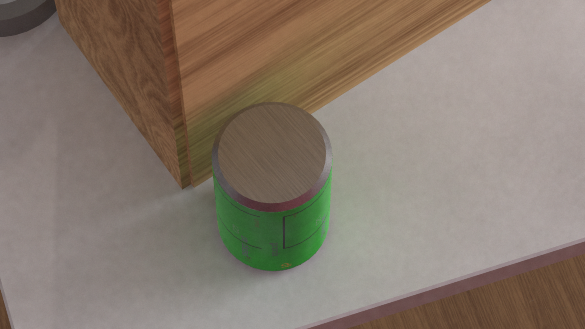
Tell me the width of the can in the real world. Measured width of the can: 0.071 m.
0.071 m

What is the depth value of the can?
1.079 m

